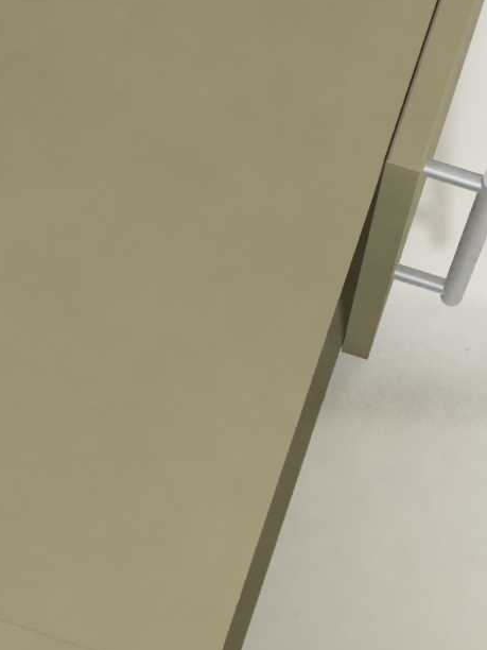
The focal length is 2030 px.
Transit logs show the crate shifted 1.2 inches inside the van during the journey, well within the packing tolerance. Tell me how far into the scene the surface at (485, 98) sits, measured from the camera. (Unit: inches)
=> 42.8 inches
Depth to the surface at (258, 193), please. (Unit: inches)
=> 31 inches
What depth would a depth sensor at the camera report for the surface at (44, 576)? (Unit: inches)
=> 29.2 inches
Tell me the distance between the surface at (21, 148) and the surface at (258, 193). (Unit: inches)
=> 3.7 inches
